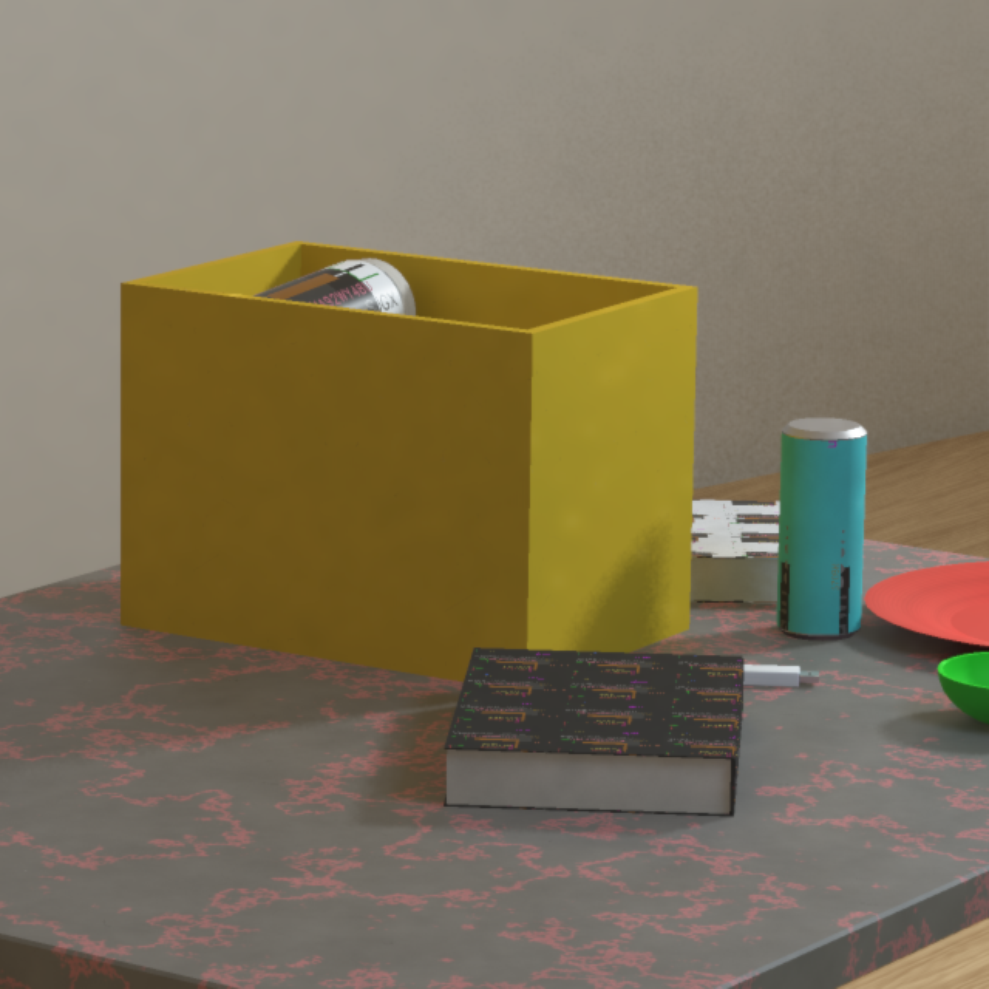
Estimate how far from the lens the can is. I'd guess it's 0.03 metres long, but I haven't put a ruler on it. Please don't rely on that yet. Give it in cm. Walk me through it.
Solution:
Physical size ≈ 14.0 cm
Edge pixels: (818, 640), (824, 418)
Apparent size = √((824 − 818)² + (640 − 418)²) = 222 px
Focal length ≈ 5300 px
Distance from the camera = focal length × physical size ÷ apparent size = 5300 × 14.0 ÷ 222 = 334.2 cm
